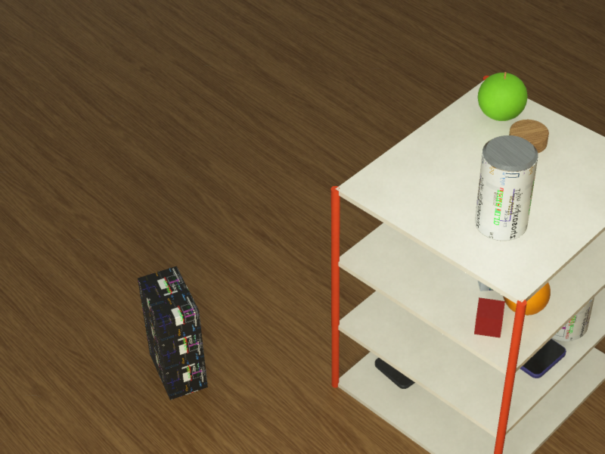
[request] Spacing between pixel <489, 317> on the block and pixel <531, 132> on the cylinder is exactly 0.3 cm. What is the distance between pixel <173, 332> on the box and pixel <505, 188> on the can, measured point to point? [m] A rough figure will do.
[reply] 0.6 m
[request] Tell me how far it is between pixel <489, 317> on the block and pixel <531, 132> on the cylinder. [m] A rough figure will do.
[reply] About 0.3 m, going by the photo. Is 0.3 cm a typo?
